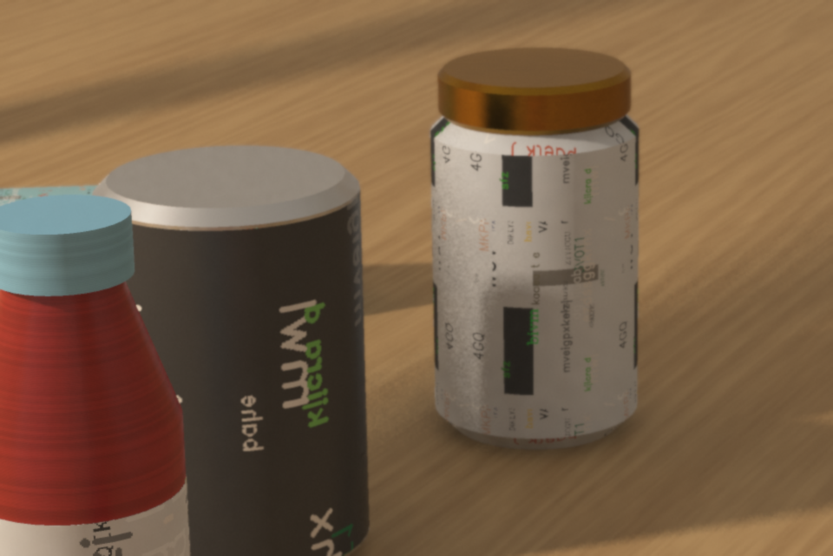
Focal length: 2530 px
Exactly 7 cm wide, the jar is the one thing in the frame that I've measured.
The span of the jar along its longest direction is 14 cm.
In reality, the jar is 7 cm wide.
